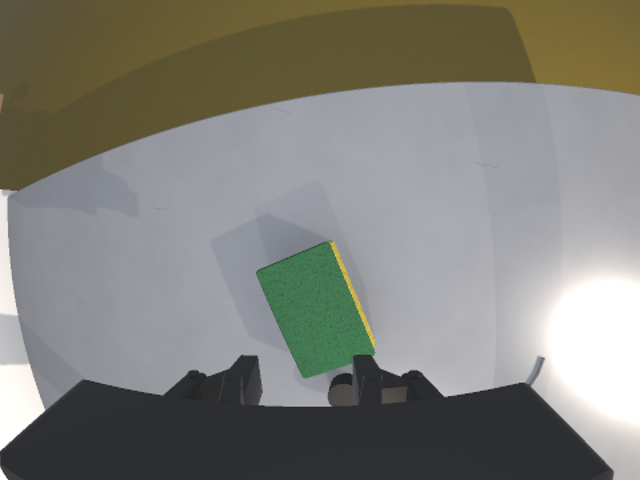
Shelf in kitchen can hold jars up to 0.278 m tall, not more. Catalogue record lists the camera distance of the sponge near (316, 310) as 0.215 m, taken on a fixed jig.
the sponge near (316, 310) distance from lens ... 0.215 m
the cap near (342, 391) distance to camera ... 0.227 m
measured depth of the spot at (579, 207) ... 0.211 m
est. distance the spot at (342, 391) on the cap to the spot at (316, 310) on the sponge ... 0.073 m
